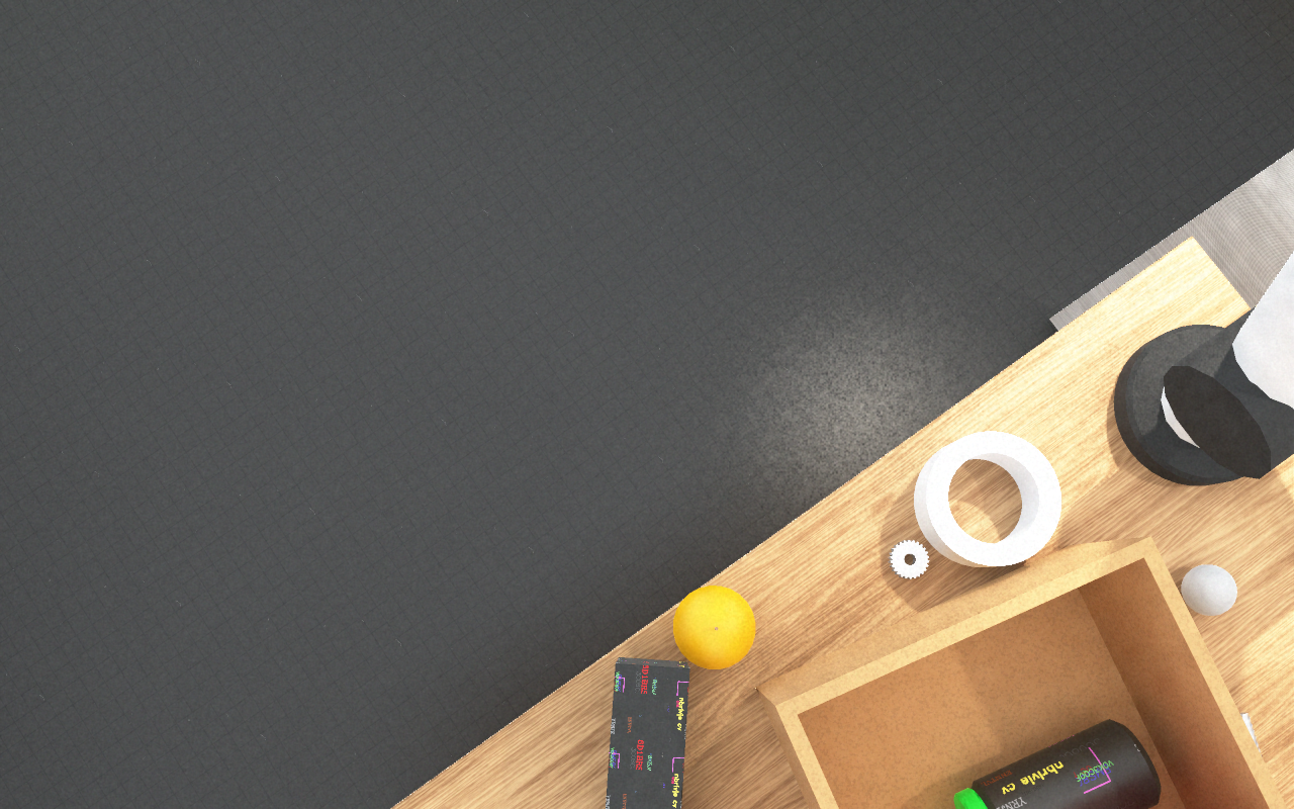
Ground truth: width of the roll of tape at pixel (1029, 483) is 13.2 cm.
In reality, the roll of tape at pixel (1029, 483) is 13.2 cm wide.
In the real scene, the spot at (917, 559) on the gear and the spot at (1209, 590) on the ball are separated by 26.3 cm, point to point.
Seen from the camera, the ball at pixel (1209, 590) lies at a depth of 109.3 cm.
